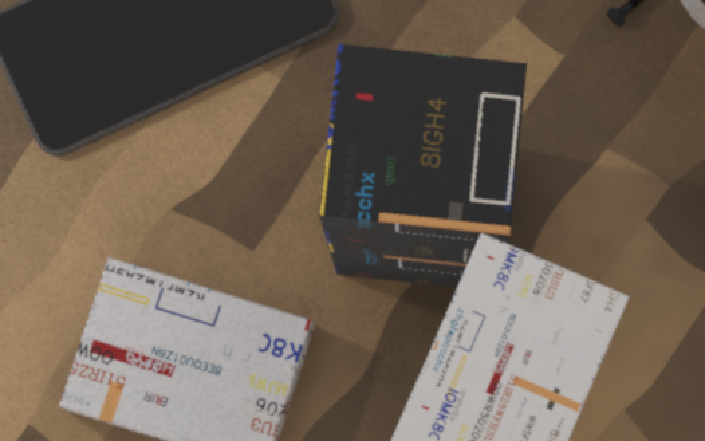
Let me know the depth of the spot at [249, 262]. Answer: 132 centimetres
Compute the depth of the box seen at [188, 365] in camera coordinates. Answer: 128 centimetres
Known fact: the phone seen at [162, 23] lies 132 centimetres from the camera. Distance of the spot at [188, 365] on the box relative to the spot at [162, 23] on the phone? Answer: 16 centimetres
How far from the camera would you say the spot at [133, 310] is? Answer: 128 centimetres
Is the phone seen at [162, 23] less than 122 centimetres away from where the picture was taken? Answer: no
